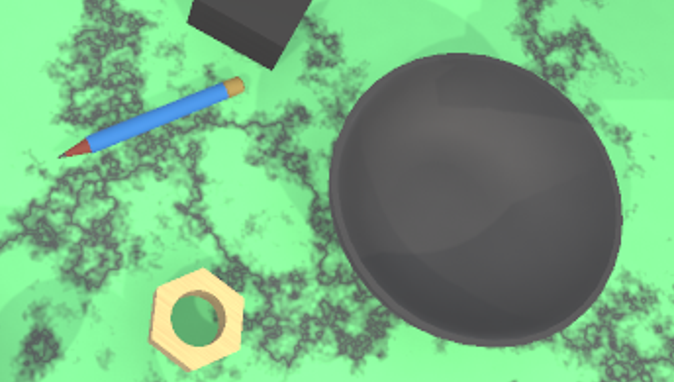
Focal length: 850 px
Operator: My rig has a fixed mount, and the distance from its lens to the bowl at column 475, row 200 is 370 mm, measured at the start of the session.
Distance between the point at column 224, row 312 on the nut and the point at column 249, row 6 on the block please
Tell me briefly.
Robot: Straight line: 123 mm.
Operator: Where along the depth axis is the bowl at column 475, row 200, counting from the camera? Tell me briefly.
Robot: 370 mm from the camera.
